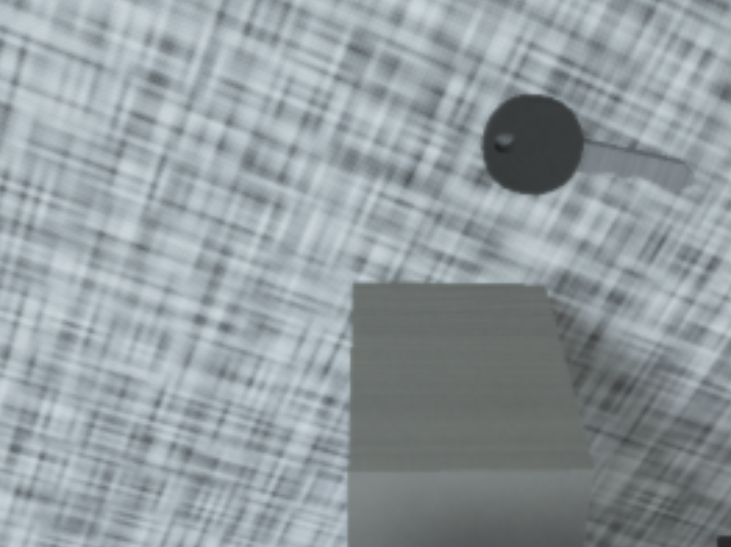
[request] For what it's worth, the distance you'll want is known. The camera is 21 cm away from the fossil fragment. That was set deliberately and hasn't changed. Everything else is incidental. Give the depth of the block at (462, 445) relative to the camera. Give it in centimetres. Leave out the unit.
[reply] 17.3
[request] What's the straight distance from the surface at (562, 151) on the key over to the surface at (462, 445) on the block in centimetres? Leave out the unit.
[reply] 6.1
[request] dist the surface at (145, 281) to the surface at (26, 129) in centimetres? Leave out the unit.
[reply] 3.5
